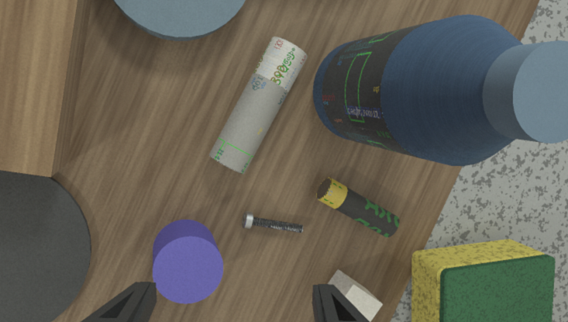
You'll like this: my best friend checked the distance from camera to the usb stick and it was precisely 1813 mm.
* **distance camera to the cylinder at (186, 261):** 227 mm
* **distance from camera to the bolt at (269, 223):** 262 mm
